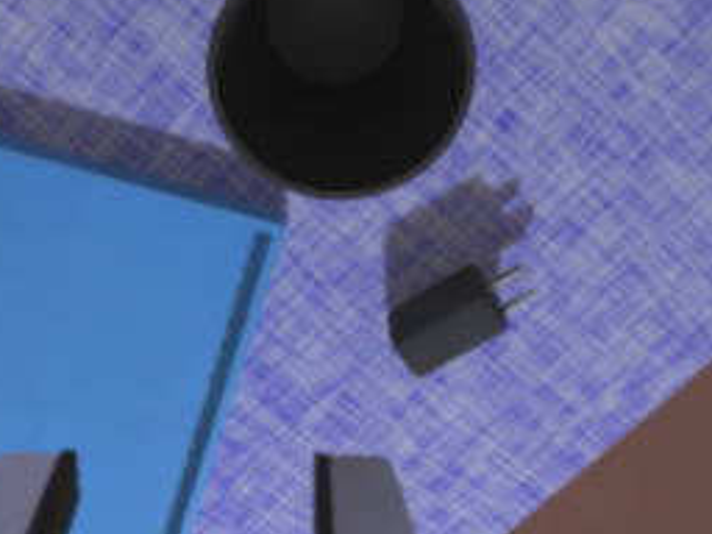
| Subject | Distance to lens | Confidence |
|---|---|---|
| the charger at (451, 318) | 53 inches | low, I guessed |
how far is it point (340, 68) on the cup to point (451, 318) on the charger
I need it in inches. approx. 4.3 inches
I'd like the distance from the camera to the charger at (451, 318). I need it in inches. approx. 17.2 inches
